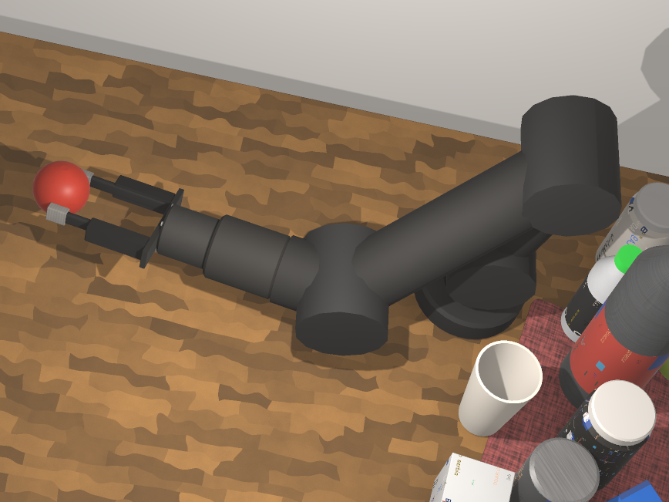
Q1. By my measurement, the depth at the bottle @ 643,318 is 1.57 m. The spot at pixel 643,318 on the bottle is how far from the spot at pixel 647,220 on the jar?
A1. 0.19 m

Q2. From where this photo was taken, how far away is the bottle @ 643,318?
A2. 1.57 m

